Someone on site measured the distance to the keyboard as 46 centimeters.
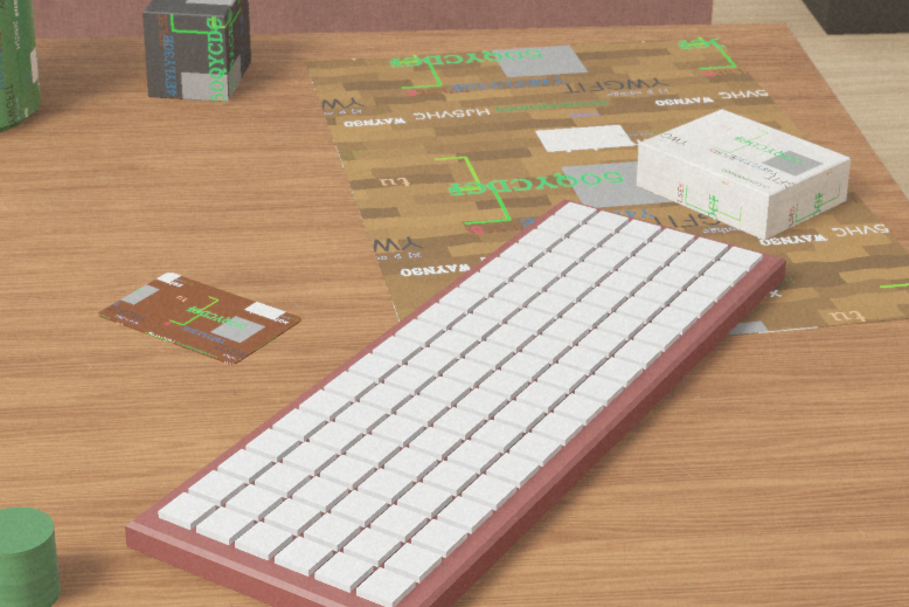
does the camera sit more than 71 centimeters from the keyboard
no

